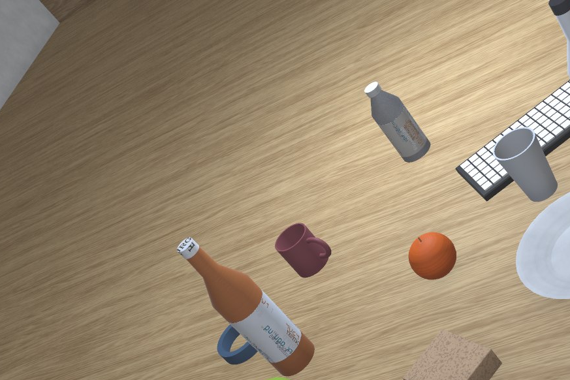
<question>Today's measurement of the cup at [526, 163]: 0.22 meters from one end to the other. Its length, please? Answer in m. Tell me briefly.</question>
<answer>0.22 meters end to end.</answer>
